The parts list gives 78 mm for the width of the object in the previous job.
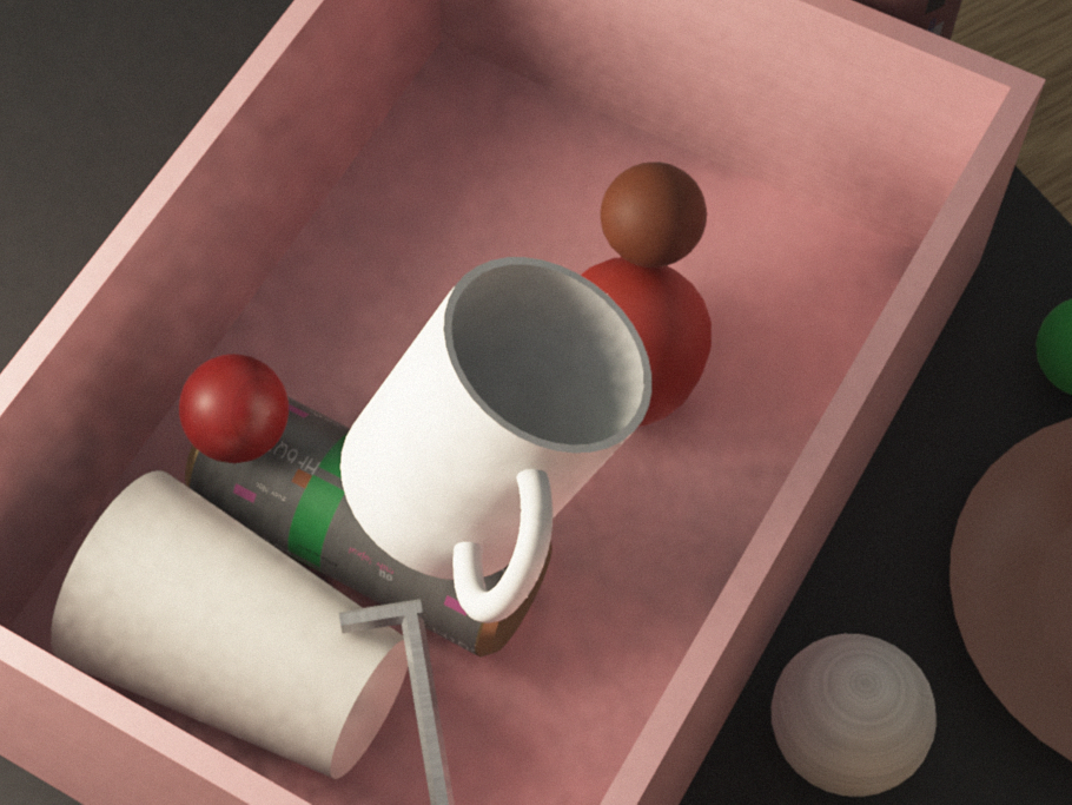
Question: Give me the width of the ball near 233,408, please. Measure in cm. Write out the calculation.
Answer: Distance from the camera: about 78.7 cm
Edges: (179, 408), (288, 408)
Apparent size = 288 - 179 = 109 px
Focal length: about 2200 px
True size = distance from the camera * apparent size / focal length = 78.7 * 109 / 2200 = 3.9 cm
